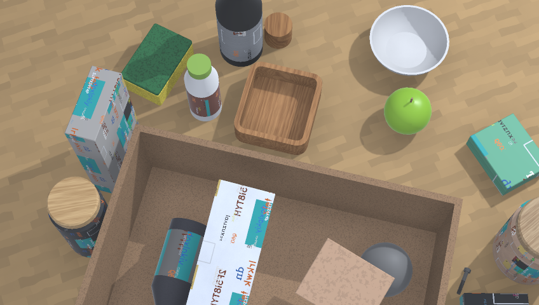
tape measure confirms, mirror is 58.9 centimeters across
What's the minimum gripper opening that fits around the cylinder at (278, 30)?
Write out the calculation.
Depth: about 119.0 cm
Edges: (264, 30), (292, 30)
Span in the image = 292 - 264 = 28 px
Focal length: about 860 px
True span = depth * span in the image / focal length = 119.0 * 28 / 860 = 3.9 cm
